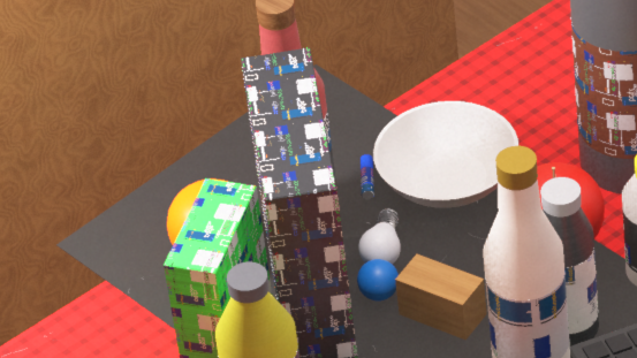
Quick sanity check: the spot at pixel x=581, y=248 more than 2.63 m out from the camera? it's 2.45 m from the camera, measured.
Nope
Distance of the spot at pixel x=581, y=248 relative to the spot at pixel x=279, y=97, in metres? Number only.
0.23
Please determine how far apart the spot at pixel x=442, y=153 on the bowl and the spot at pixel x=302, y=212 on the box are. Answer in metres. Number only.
0.29
